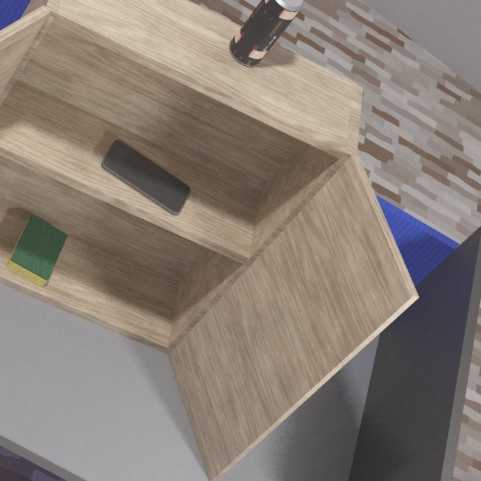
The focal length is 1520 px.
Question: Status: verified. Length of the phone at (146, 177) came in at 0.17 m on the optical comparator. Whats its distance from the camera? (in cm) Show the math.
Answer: Actual span = 17.0 cm (your figure)
Edge pixels: (107, 151), (184, 203)
Span in the image = sqrt((184 - 107)^2 + (203 - 151)^2) = 93 px
Depth = focal length * actual span / span in the image = 1520 * 17.0 / 93 = 277.8 cm
